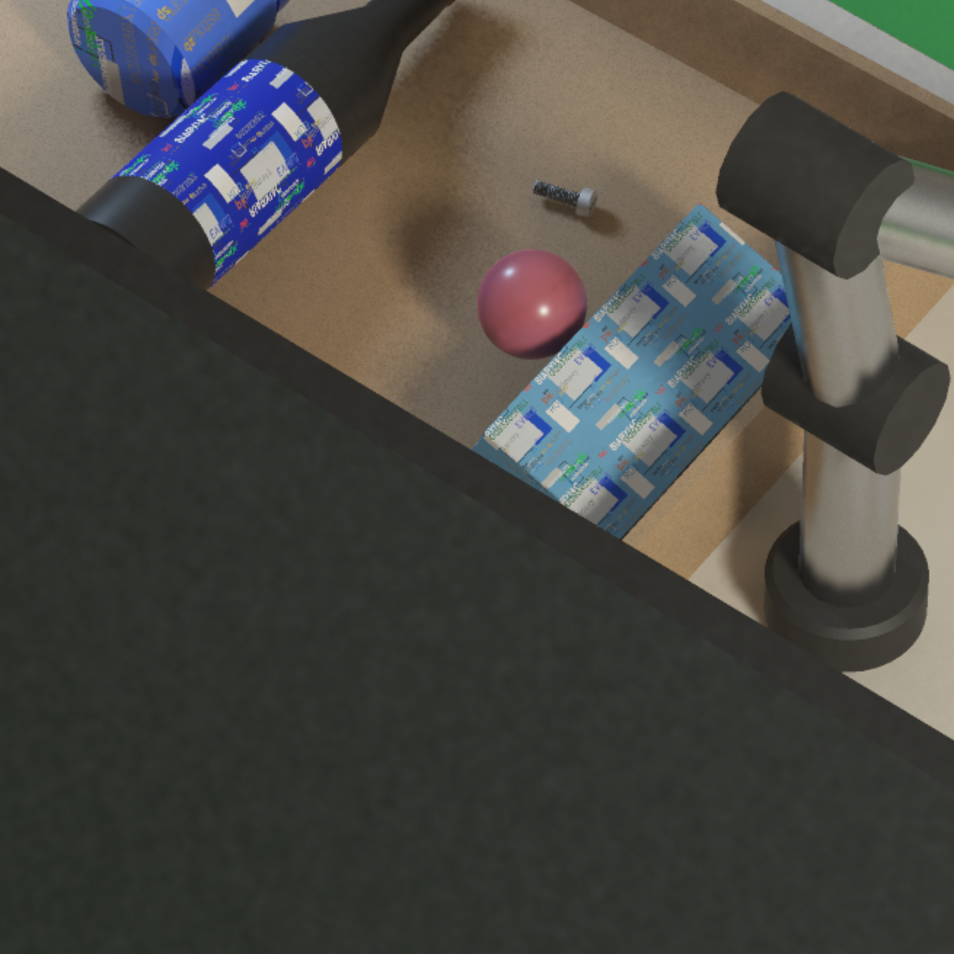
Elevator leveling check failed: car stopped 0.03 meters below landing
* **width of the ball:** 0.05 meters
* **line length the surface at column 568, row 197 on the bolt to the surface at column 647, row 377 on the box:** 0.16 meters
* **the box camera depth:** 3.85 meters
